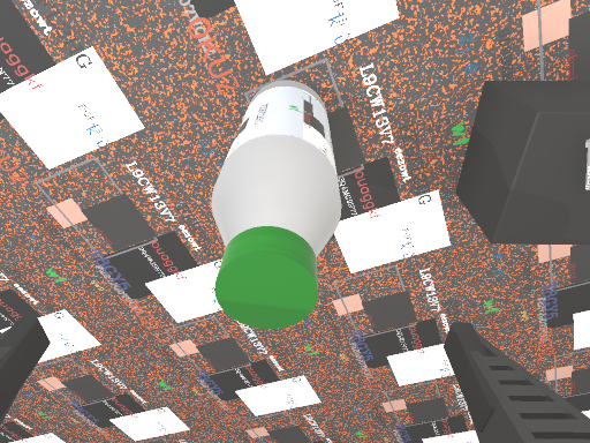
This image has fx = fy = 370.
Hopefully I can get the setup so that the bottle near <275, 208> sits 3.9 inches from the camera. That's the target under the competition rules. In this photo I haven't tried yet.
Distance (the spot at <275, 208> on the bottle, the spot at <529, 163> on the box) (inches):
5.4
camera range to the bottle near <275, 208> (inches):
4.6
